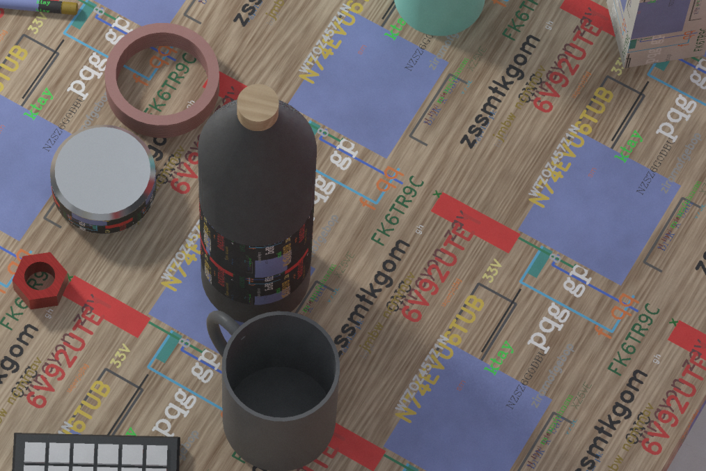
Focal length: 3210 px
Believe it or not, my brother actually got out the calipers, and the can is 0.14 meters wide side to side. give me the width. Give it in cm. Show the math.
Physical size = 14.0 cm, as given
Answer: 14.0 cm
